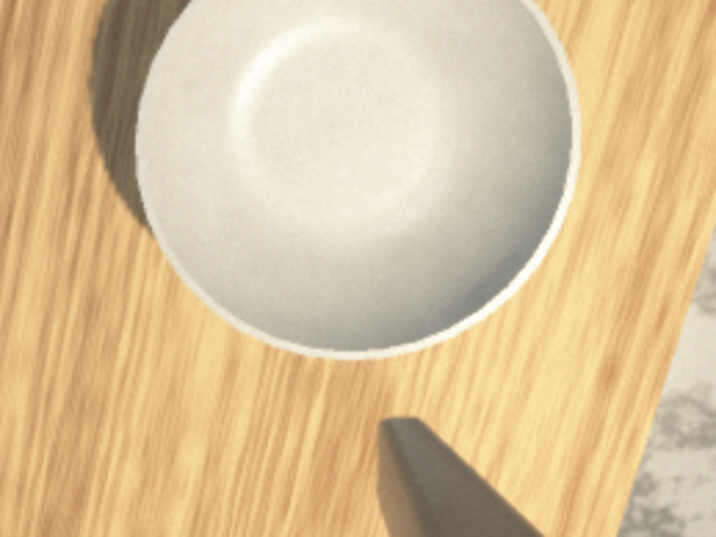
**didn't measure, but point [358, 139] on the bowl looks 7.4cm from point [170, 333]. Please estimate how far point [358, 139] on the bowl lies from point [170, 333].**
Just about 10.1cm.

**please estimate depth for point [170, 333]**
Point [170, 333] sits about 40.1cm away.

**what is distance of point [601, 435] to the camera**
44.1cm from the camera.

